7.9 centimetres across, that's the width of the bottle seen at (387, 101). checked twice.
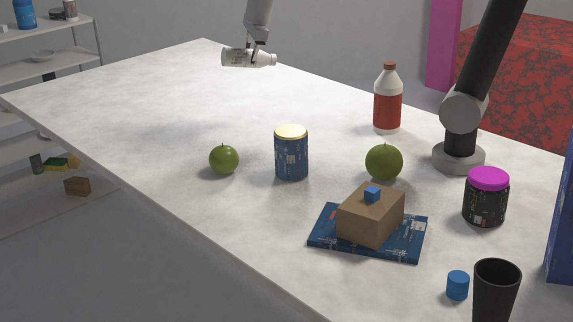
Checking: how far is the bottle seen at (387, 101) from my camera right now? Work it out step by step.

Actual span = 7.9 cm (from the question)
Endpoints: (374, 97), (401, 98)
Apparent span = sqrt((401 - 374)^2 + (98 - 97)^2) = 27 px
Focal length ≈ 610 px
Distance from the camera = focal length * actual span / apparent span = 610 * 7.9 / 27 = 178.5 cm
